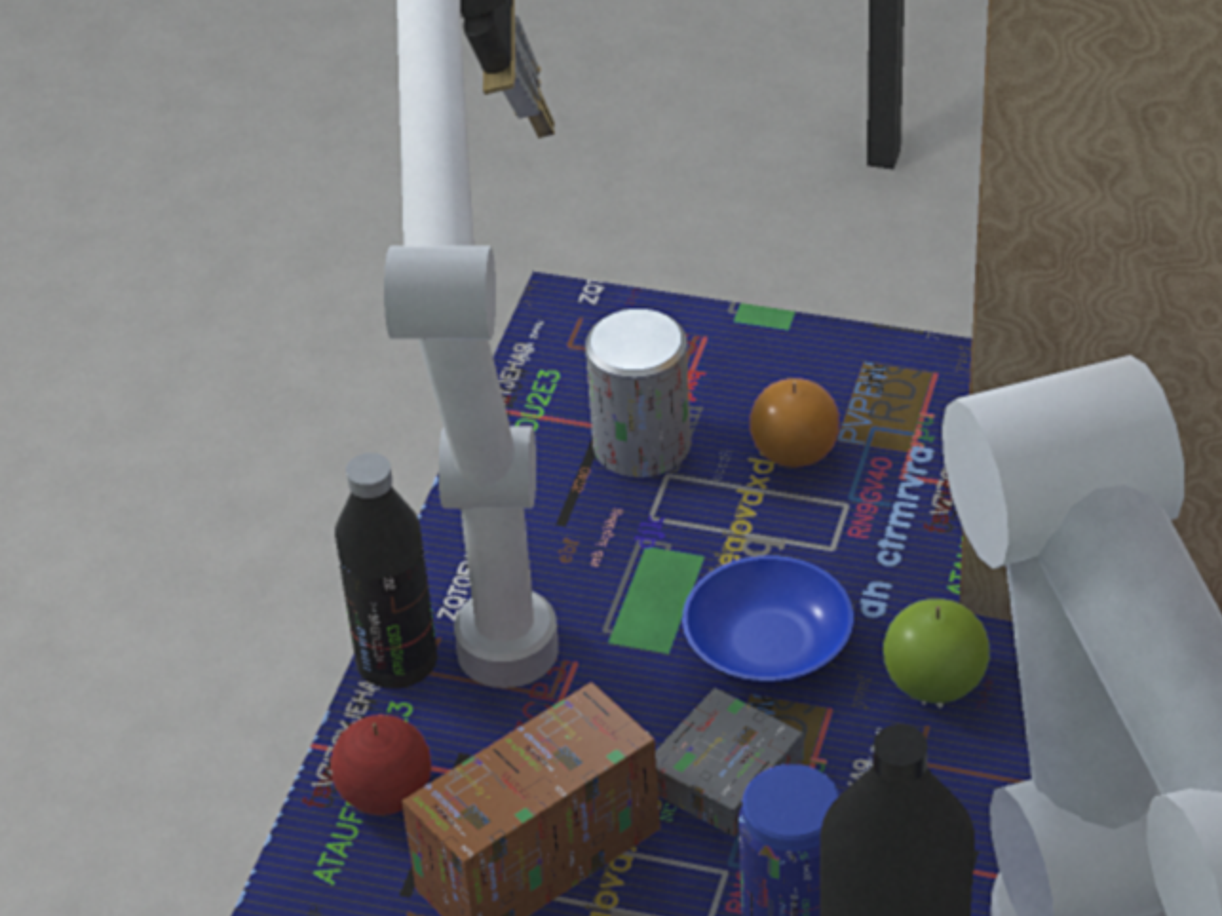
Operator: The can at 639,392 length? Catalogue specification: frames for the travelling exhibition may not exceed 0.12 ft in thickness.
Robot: 0.4 ft
